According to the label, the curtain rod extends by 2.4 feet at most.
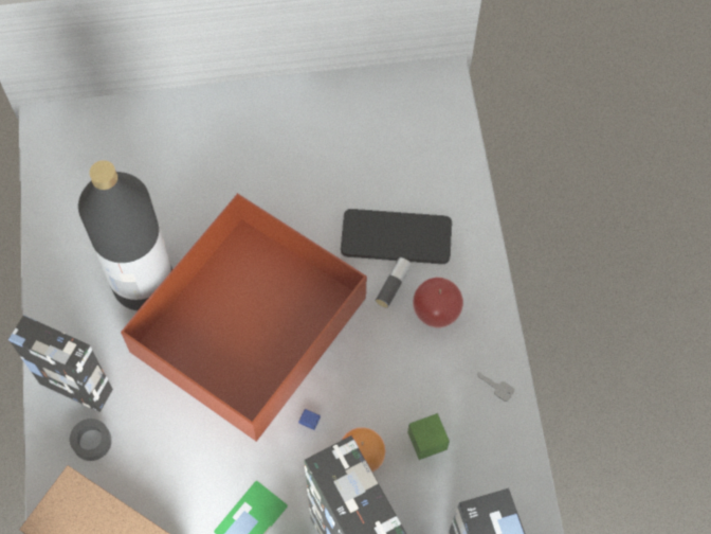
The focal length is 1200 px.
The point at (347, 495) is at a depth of 4 feet.
